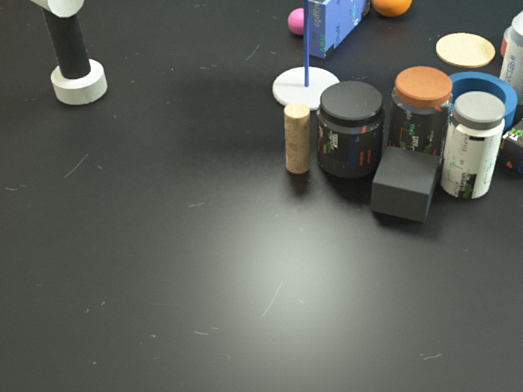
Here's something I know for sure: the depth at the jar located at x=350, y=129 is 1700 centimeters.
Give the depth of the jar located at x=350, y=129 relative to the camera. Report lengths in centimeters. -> 1700 centimeters can't be right. It looks like about 81.1 centimeters.
